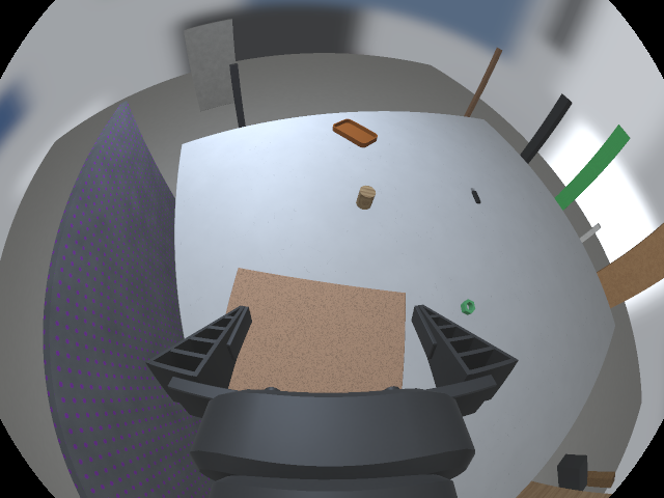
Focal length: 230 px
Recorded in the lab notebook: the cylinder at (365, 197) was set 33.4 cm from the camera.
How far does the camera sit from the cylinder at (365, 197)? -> 33.4 cm
